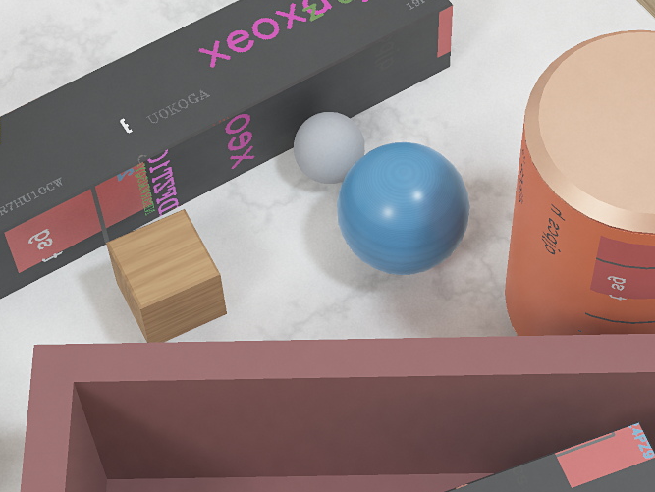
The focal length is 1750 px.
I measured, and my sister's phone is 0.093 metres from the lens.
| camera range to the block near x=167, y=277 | 0.589 metres |
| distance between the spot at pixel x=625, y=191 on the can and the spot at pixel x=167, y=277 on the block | 0.165 metres |
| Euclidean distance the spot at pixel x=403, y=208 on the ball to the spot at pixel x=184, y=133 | 0.083 metres |
